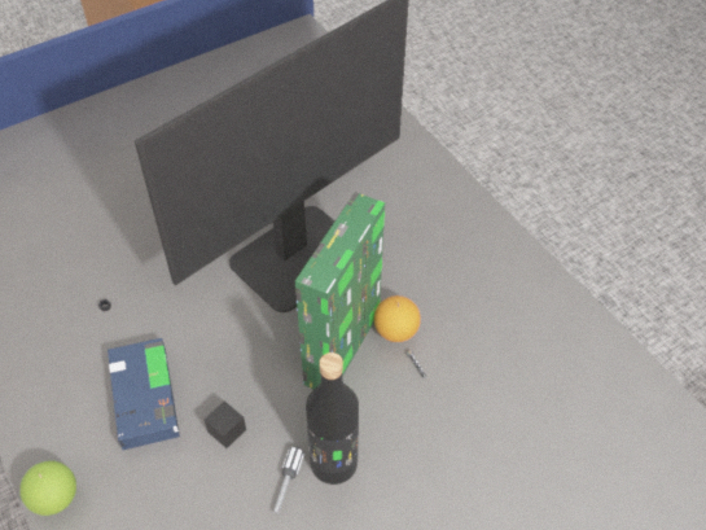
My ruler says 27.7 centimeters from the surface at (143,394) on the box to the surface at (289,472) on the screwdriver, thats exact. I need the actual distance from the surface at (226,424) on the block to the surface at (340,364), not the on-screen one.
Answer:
About 31.9 centimeters.
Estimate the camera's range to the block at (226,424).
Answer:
About 135.6 centimeters.
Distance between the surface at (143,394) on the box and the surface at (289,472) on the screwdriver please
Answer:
27.7 centimeters.
